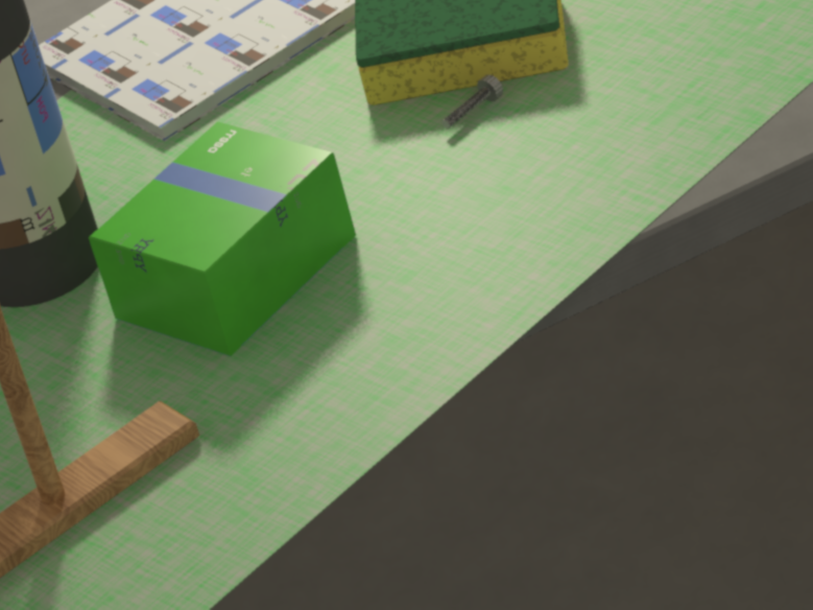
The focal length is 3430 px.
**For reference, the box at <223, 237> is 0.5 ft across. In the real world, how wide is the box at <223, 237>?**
0.5 ft

